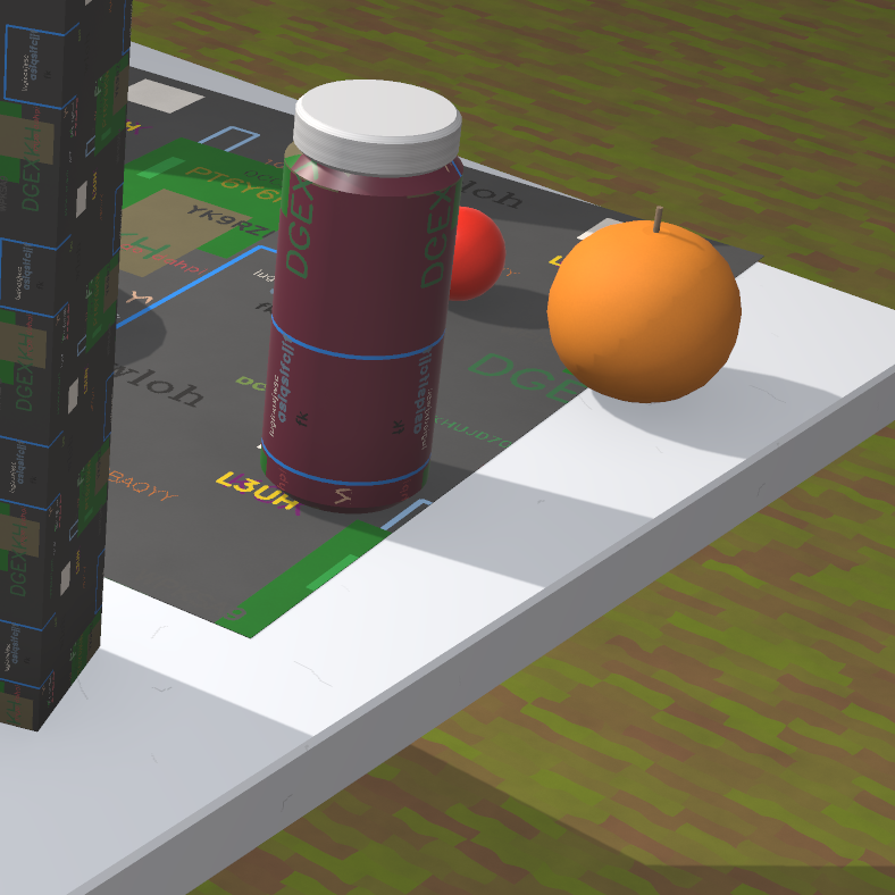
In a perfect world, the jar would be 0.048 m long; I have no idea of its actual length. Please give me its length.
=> 0.154 m
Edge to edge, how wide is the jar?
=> 0.061 m
